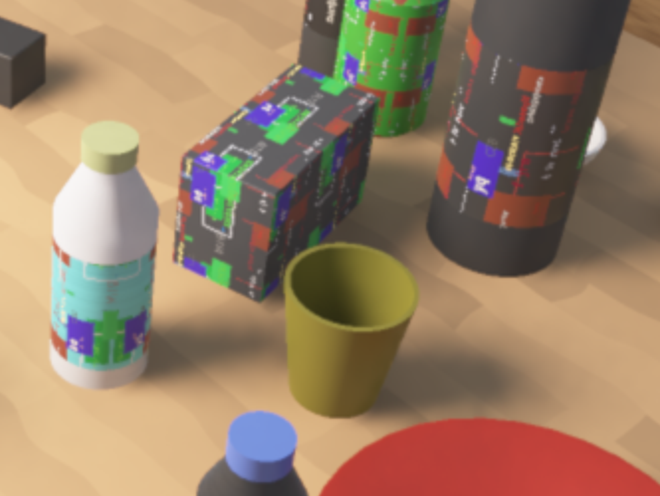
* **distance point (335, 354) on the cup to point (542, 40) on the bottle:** 0.218 m
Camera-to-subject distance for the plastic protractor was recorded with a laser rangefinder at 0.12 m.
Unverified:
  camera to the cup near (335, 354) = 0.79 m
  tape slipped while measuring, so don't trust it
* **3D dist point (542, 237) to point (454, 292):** 0.066 m
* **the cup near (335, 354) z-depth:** 0.809 m
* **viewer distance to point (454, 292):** 0.953 m
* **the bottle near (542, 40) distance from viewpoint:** 0.864 m
